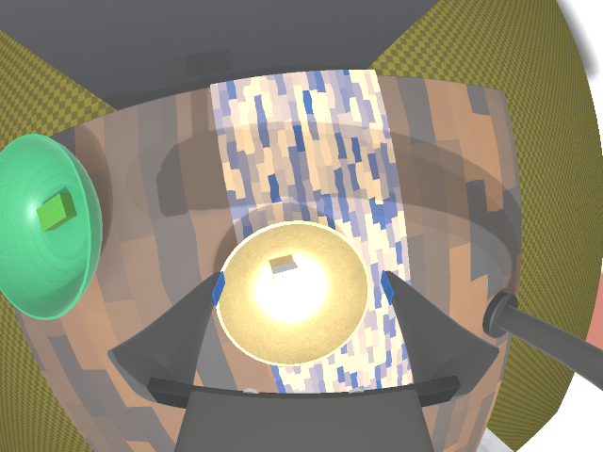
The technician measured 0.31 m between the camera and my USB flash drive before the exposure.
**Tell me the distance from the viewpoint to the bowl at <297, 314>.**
0.306 m

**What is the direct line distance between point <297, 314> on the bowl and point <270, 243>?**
0.093 m

